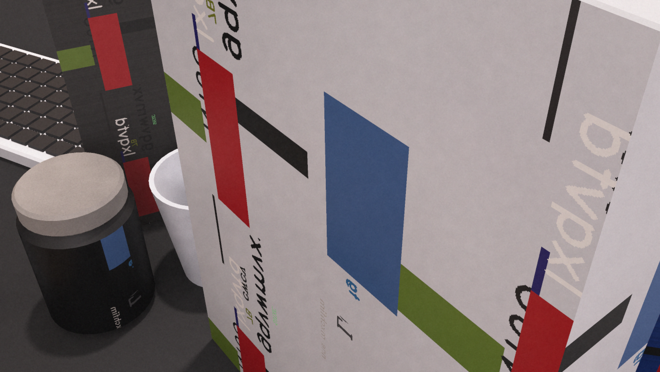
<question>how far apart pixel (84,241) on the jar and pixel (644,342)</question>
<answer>28.4 centimeters</answer>
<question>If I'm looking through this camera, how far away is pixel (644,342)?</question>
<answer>22.1 centimeters</answer>
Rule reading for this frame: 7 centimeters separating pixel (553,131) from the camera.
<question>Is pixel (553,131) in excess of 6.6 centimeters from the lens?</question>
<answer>yes</answer>
